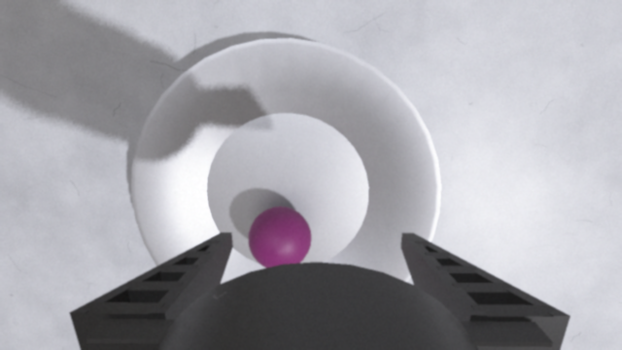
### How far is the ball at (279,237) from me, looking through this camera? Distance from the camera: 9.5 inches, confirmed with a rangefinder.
9.5 inches

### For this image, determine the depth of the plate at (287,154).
10.9 inches

